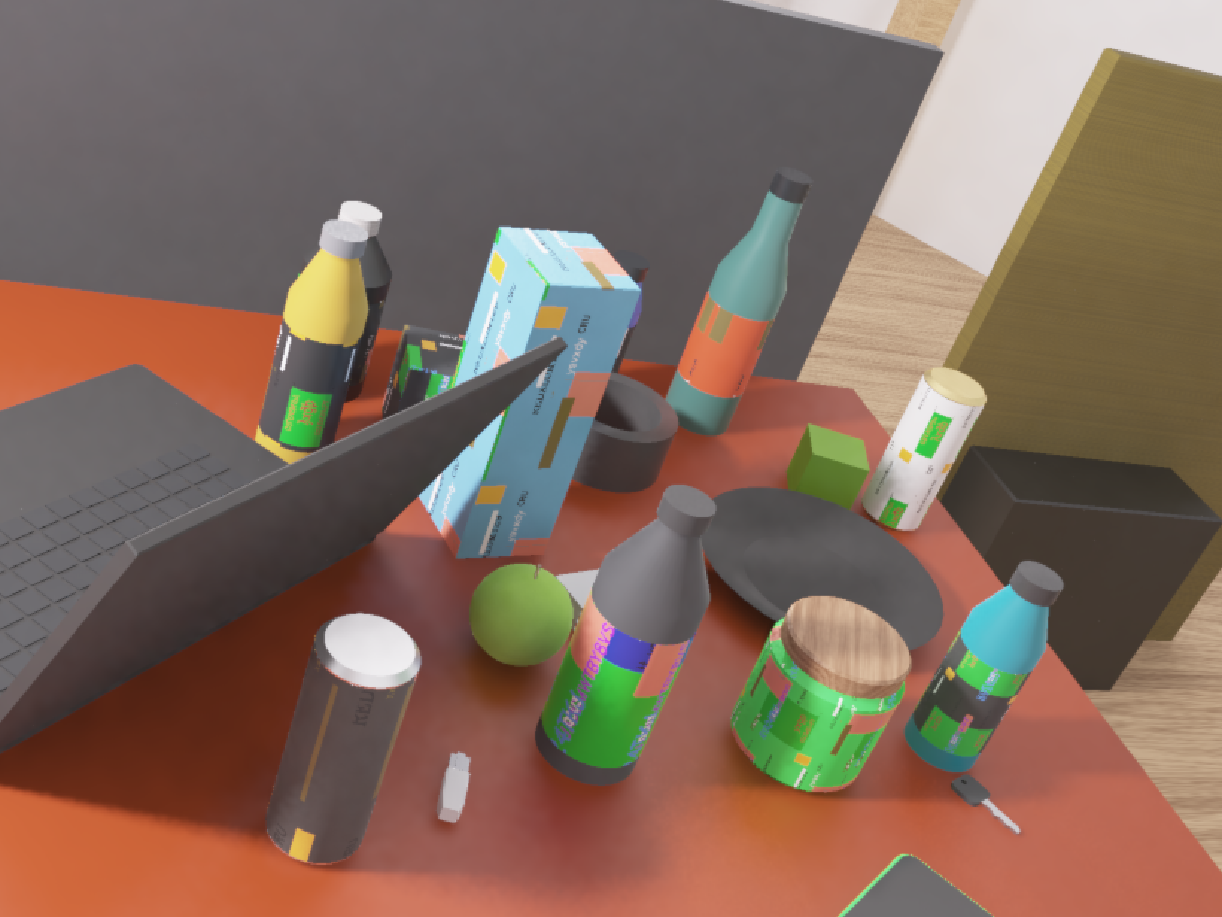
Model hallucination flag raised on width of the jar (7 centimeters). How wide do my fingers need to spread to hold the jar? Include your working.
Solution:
Depth ≈ 93.2 cm
Edges: (756, 662), (884, 726)
Size in the image = sqrt((884 - 756)^2 + (726 - 662)^2) = 143 px
Focal length ≈ 1510 px
True size = depth * size in the image / focal length = 93.2 * 143 / 1510 = 8.8 cm
